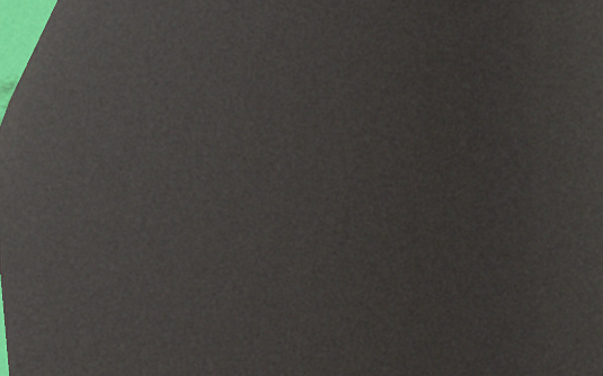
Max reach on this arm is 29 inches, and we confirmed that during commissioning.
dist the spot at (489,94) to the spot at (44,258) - 1.8 inches
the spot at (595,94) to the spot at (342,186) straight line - 0.9 inches
